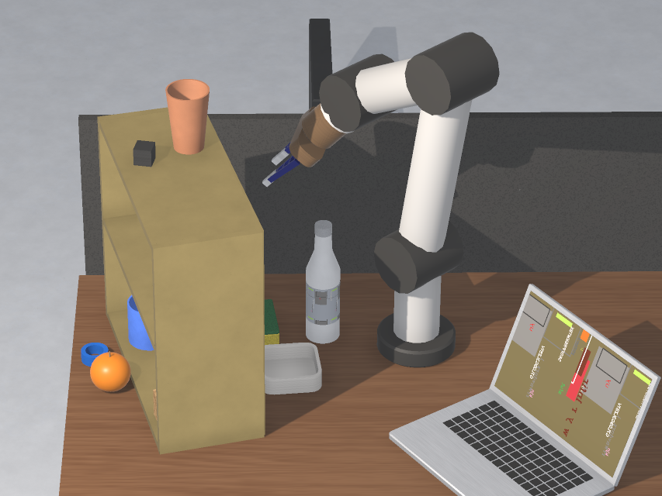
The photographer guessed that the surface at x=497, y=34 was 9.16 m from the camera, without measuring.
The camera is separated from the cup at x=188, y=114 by 4.66 m.
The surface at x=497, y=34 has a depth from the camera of 7.3 m.
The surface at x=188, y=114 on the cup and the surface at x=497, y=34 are 2.75 m apart.
